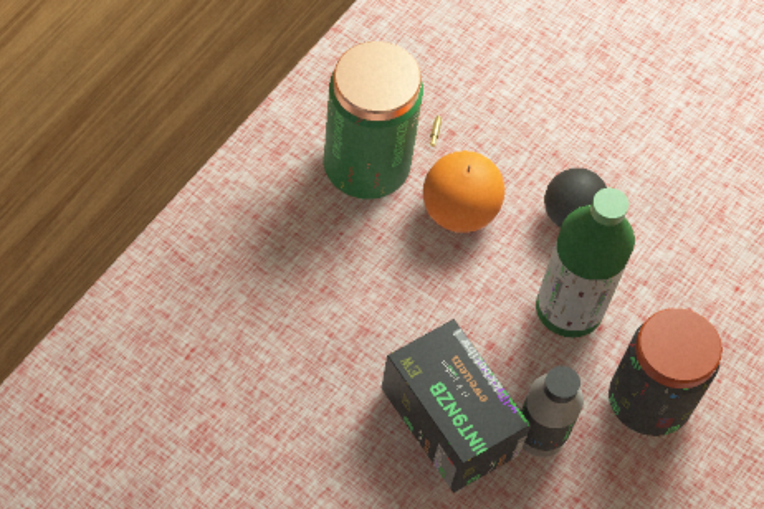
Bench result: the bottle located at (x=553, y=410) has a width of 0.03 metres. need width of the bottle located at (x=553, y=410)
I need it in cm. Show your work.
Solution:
Actual span: about 3.0 cm (as stated)
No estimate is needed, so the answer is 3.0 cm.
